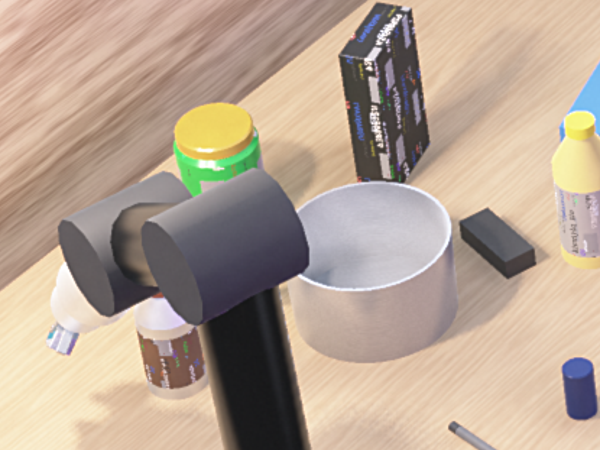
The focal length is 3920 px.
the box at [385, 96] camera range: 3.98 metres
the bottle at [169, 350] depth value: 3.79 metres
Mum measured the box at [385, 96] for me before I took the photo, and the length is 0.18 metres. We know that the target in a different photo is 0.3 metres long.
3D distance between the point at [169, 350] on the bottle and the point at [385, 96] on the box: 0.37 metres
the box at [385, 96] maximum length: 0.18 metres
